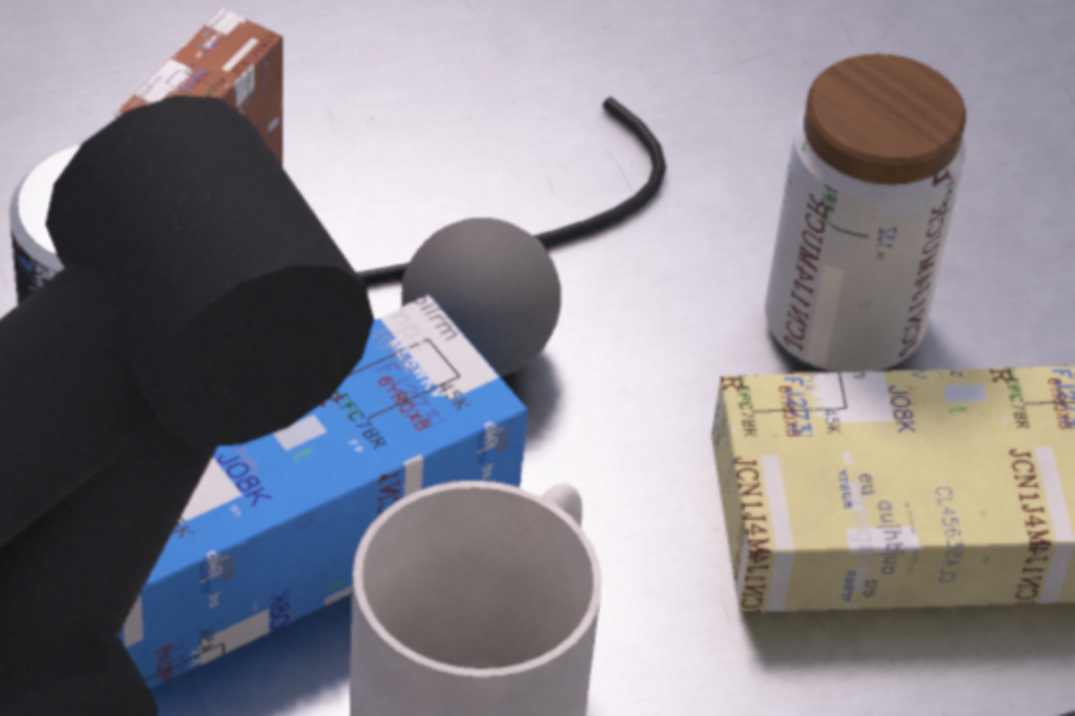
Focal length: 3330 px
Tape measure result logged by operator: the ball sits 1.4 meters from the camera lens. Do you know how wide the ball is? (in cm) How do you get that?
Distance from the camera = 140.0 cm, as given
Edges: (426, 240), (552, 331)
Size in pixels = √((552 - 426)² + (331 - 240)²) = 155 px
True size = distance from the camera × size in pixels / focal length = 140.0 × 155 / 3330 = 6.5 cm
